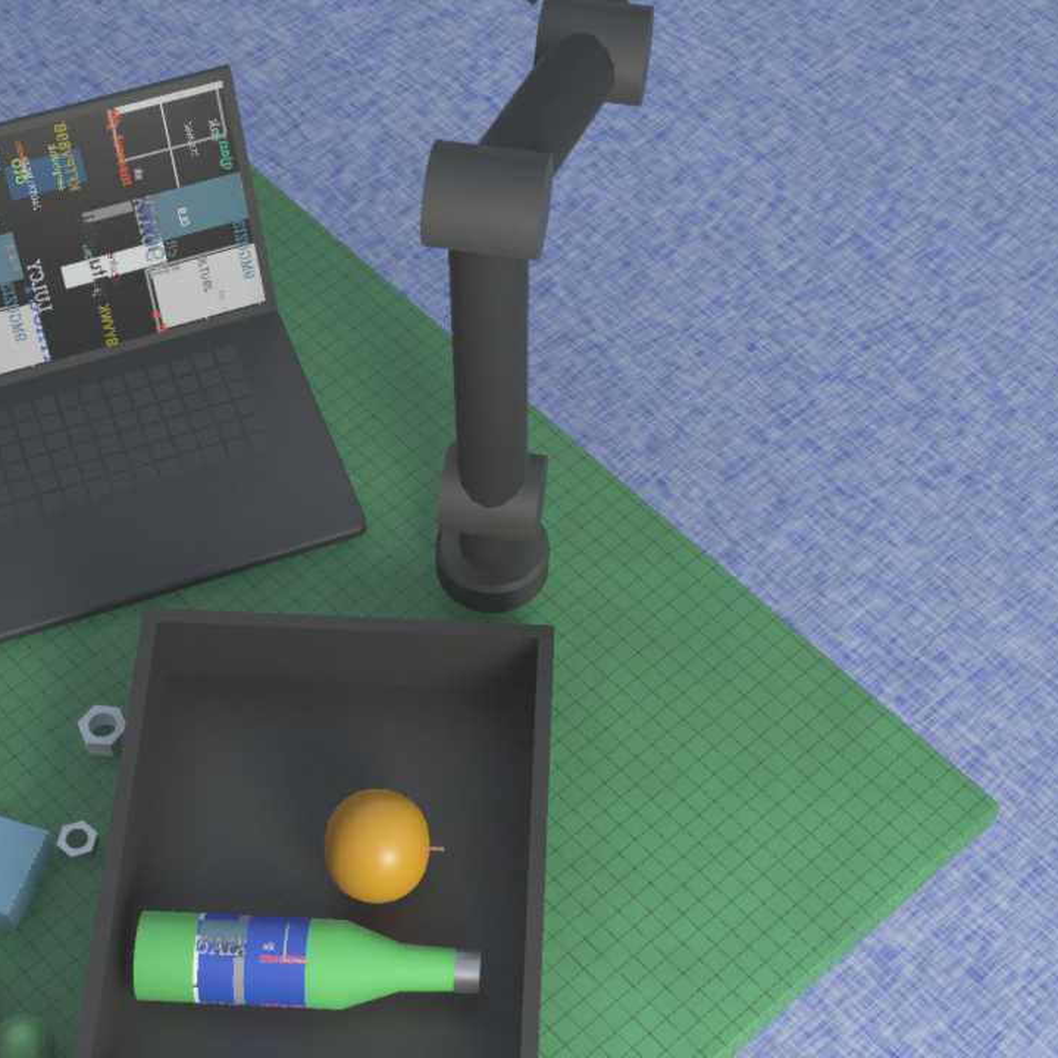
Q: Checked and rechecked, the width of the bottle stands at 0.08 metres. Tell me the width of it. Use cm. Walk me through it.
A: True size ≈ 8.0 cm (from the question)
There's nothing to calculate: the width is 8.0 cm.
